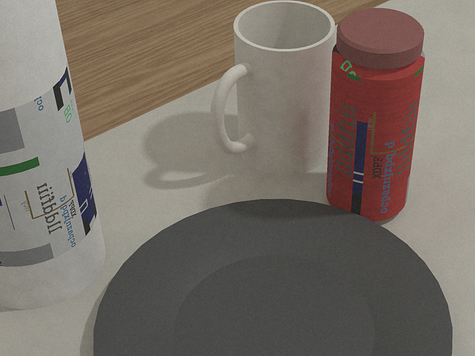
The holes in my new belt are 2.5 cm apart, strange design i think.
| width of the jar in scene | 5.8 cm |
